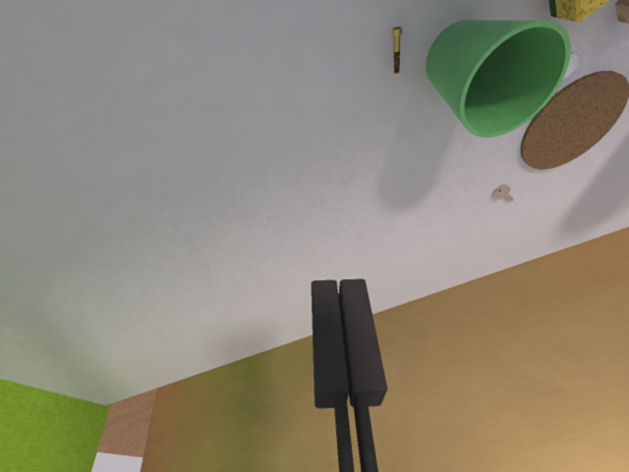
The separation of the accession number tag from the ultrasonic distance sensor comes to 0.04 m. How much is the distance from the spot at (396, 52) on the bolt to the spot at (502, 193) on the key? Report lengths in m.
0.234 m

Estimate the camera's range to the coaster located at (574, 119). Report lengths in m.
0.301 m

